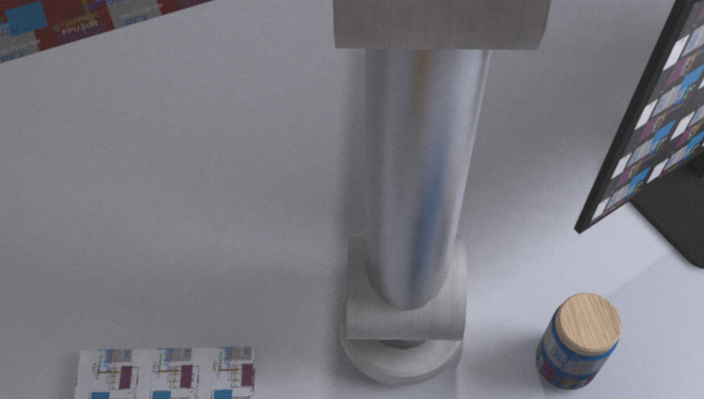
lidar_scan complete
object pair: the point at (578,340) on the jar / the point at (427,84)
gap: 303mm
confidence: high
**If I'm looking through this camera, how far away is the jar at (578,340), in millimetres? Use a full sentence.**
Seen from the camera, the jar at (578,340) lies at a depth of 619mm.

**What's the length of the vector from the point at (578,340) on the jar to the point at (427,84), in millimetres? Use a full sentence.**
Going straight from the point at (578,340) on the jar to the point at (427,84) covers 303mm.

